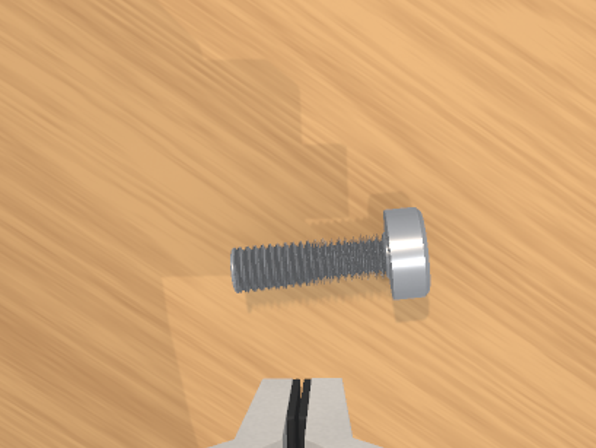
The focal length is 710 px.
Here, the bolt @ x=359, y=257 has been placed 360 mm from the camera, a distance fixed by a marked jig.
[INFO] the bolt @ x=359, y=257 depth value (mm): 360
